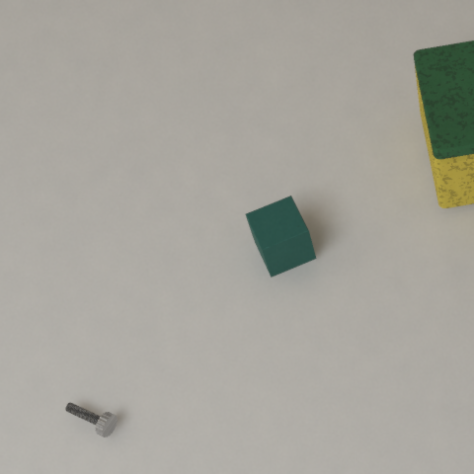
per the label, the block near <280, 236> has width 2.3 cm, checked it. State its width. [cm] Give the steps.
Real size = 2.3 cm (from the question)
No estimate is needed, so the answer is 2.3 cm.
